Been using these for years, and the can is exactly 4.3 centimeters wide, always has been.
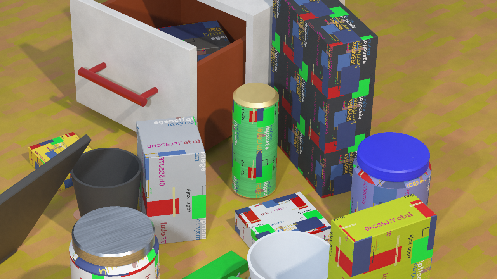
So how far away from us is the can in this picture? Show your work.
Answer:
Physical size ≈ 4.3 cm (given)
Edge pixels: (232, 140), (277, 141)
Size in the image = √((277 - 232)² + (141 - 140)²) = 45 px
Focal length ≈ 1270 px
Distance = focal length × physical size / size in the image = 1270 × 4.3 / 45 = 121.4 cm
